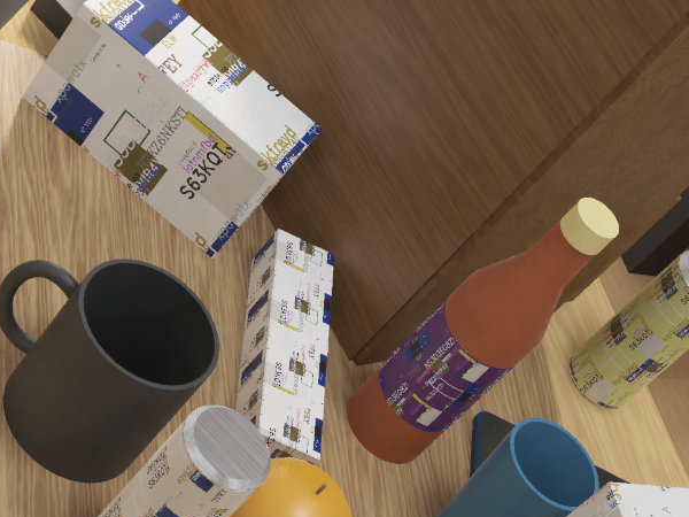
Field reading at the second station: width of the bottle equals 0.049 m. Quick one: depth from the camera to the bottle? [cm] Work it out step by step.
True size ≈ 4.9 cm (from the question)
Edges: (451, 293), (520, 361)
Size in pixels = √((520 − 451)² + (361 − 293)²) = 97 px
Focal length ≈ 1950 px
Distance = focal length × true size ÷ size in pixels = 1950 × 4.9 ÷ 97 = 98.5 cm
